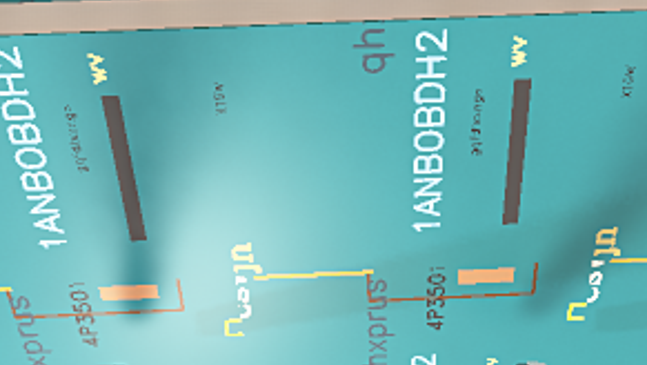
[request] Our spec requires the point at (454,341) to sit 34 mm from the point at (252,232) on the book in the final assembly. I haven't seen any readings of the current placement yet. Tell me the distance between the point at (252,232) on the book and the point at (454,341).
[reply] The segment joining the point at (252,232) on the book and the point at (454,341) has a length of 46 mm.
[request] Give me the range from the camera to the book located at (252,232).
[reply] Relative to the camera, the book located at (252,232) sits at a depth of 114 mm.
